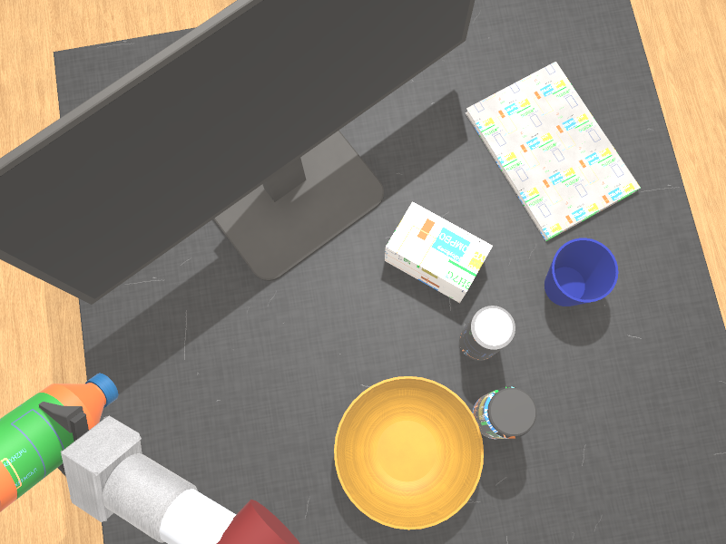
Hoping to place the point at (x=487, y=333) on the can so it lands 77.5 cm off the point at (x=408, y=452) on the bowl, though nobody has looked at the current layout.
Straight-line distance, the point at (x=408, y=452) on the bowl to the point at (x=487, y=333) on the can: 21.1 cm.
